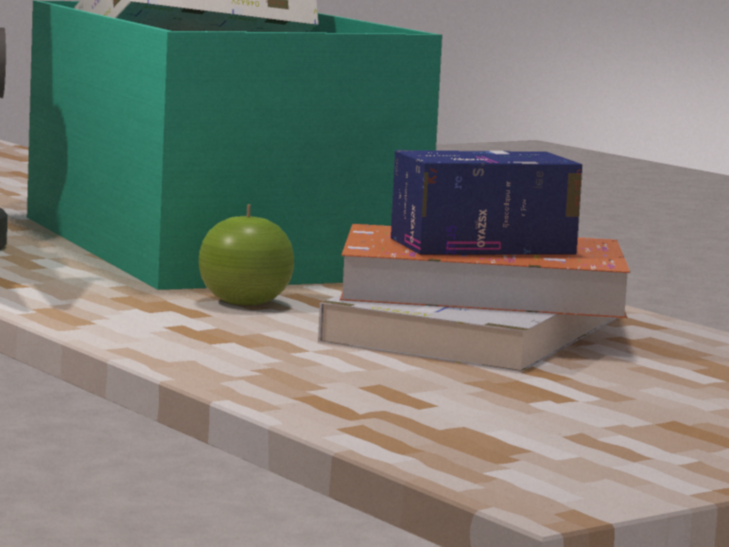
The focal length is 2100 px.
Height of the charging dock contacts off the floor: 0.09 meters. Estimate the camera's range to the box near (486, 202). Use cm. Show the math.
Physical size ≈ 14.7 cm
Endpoints: (392, 202), (580, 202)
Size in pixels = 580 - 392 = 188 px
Depth = focal length · physical size / size in pixels = 2100 · 14.7 / 188 = 164.2 cm
